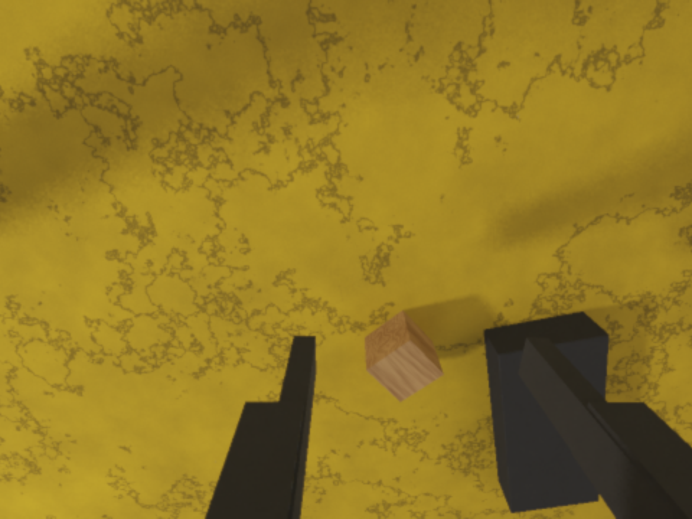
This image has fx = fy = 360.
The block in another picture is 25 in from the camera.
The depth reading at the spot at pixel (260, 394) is 11.3 in.
